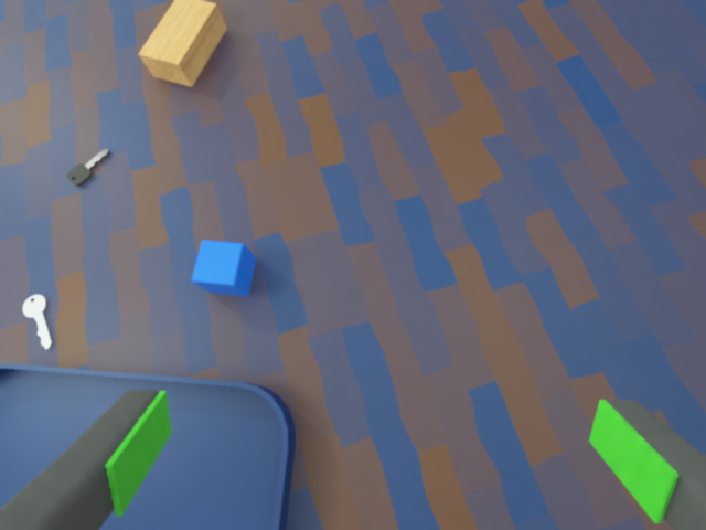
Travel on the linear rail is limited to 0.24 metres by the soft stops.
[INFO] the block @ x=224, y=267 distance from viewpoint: 0.293 metres
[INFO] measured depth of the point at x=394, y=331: 0.302 metres
